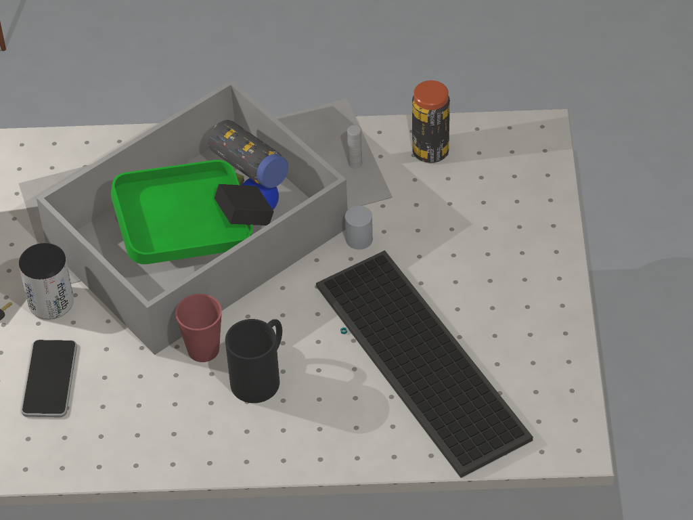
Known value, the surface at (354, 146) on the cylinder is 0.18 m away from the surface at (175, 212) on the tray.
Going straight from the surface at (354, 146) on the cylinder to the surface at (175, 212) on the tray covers 0.18 m.
